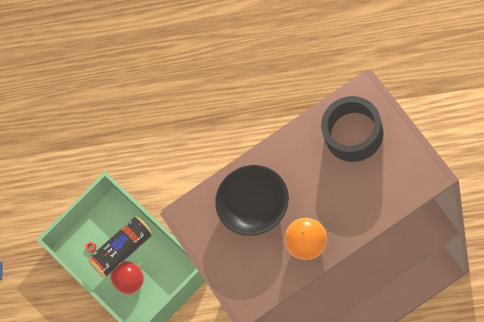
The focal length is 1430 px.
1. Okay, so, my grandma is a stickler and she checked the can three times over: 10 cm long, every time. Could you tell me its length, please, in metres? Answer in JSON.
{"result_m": 0.1}
